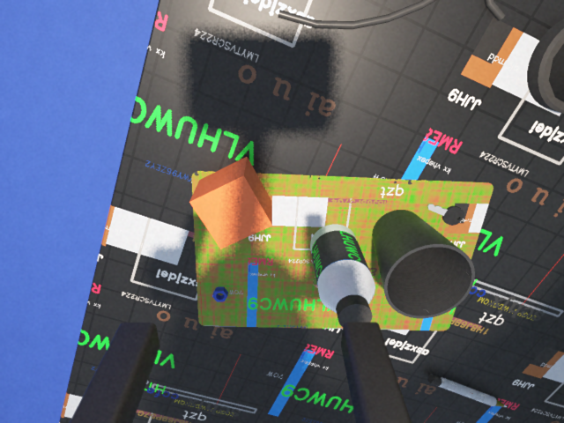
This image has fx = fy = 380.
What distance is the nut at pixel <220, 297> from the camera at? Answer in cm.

47.2 cm

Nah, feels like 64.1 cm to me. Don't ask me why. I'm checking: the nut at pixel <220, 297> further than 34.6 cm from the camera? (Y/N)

Y

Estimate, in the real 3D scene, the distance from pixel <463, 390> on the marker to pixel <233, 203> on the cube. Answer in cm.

44.6 cm

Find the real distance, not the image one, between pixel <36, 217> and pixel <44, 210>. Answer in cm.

4.4 cm

